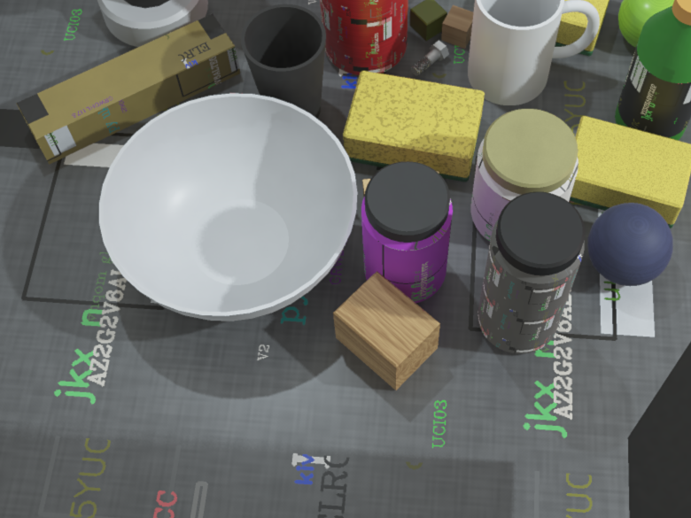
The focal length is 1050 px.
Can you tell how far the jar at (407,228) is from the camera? approx. 73.1 cm
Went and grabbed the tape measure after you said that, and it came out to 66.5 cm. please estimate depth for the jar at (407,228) 66.5 cm
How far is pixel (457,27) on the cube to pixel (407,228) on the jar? approx. 25.3 cm
